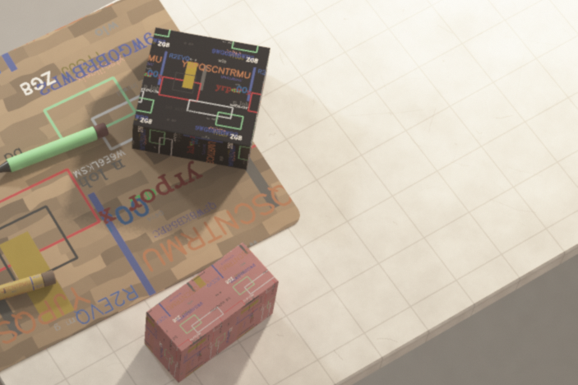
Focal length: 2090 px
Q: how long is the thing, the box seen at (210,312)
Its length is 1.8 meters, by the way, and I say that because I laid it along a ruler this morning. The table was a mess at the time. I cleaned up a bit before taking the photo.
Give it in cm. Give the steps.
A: 1.8 meters can't be right, so I'll go by the picture.
Distance ≈ 207.9 cm
Edge pixels: (153, 353), (267, 269)
Apparent size = √((267 - 153)² + (353 - 269)²) = 142 px
True size = distance × apparent size / focal length = 207.9 × 142 / 2090 = 14.1 cm
